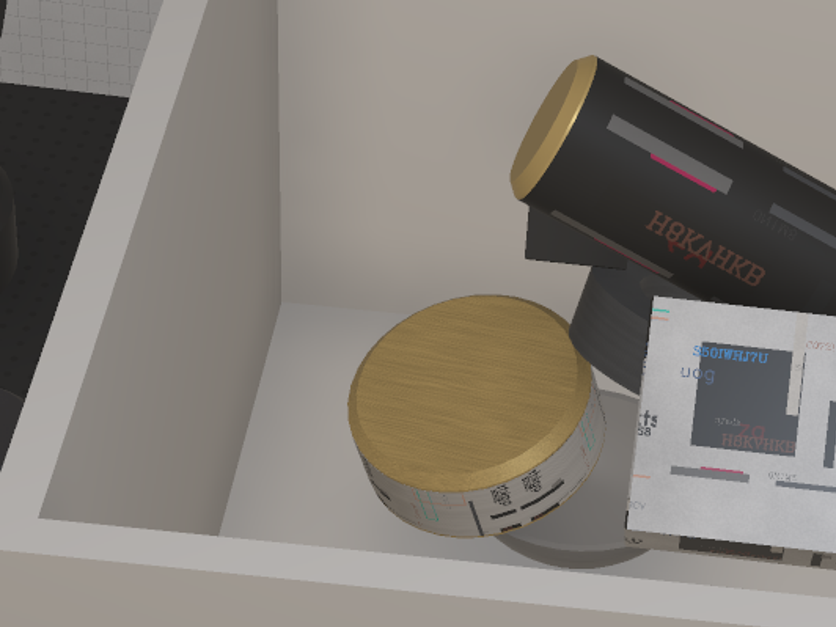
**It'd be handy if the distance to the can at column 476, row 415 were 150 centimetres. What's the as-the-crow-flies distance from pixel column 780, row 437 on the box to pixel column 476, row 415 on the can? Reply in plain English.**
Pixel column 780, row 437 on the box and pixel column 476, row 415 on the can are 12.5 centimetres apart.

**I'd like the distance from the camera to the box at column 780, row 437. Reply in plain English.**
Relative to the camera, the box at column 780, row 437 sits at a depth of 114 centimetres.

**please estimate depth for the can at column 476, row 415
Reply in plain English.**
Relative to the camera, the can at column 476, row 415 sits at a depth of 121.5 centimetres.

